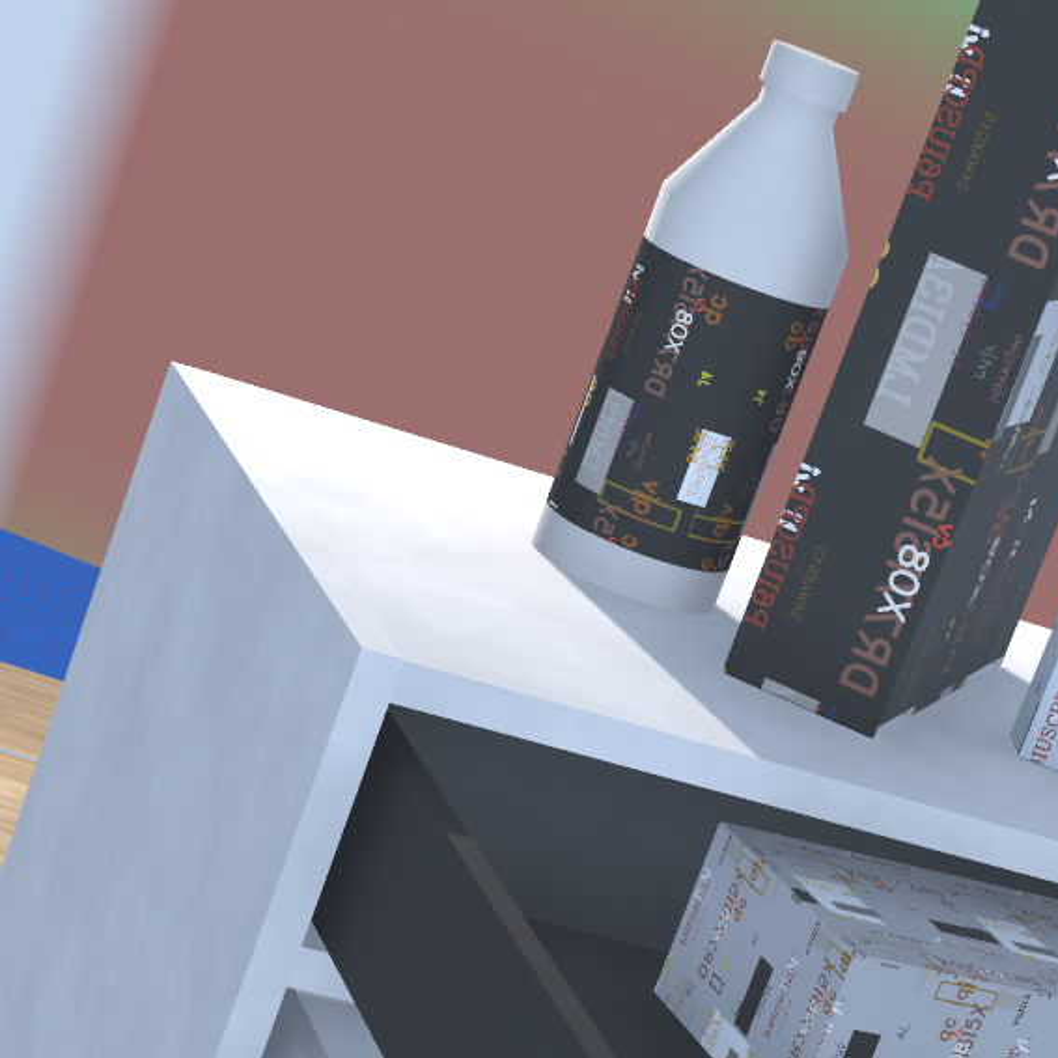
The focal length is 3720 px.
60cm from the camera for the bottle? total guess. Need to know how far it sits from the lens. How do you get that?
Actual size ≈ 18.6 cm
Edge pixels: (615, 592), (817, 54)
Size in pixels = √((817 - 615)² + (592 - 54)²) = 575 px
Depth = focal length × actual size / size in pixels = 3720 × 18.6 / 575 = 120.3 cm
